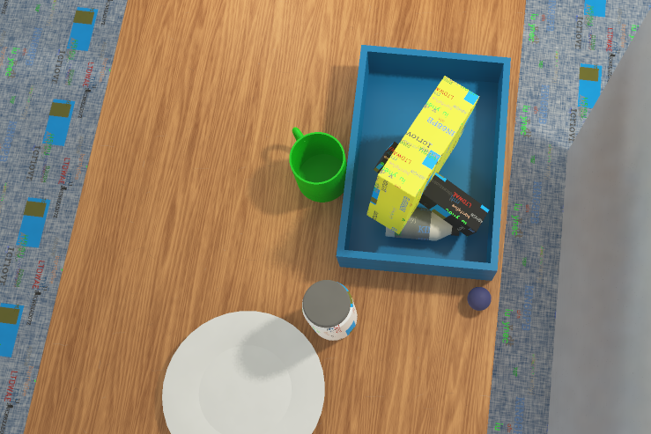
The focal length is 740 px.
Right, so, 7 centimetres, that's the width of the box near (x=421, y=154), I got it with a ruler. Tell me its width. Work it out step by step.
True span ~ 7.0 cm, as given
So the width is 7.0 cm.
